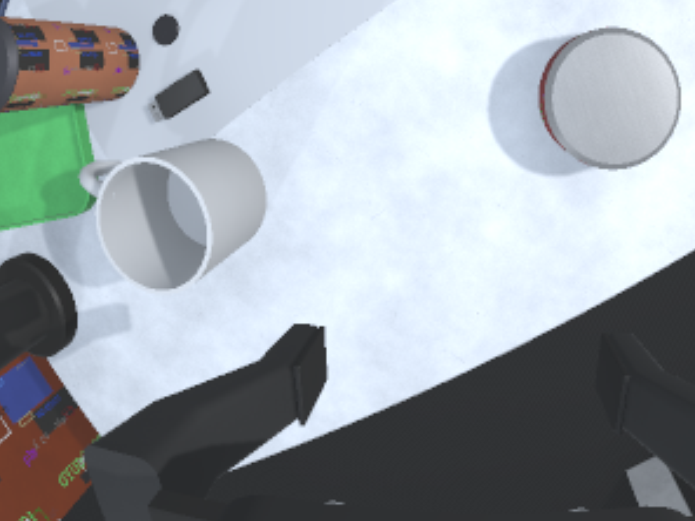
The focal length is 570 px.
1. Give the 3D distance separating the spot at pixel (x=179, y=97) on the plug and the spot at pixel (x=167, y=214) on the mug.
approx. 83 millimeters
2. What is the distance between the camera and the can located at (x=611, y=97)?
approx. 284 millimeters
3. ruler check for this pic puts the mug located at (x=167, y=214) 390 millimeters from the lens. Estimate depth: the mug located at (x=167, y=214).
390 millimeters
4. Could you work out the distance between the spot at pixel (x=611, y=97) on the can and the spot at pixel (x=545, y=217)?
approx. 92 millimeters
